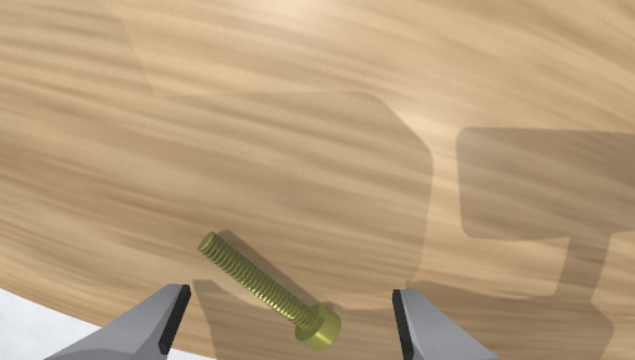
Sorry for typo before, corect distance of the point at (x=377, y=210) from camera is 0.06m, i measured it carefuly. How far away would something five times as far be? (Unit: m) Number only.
0.3

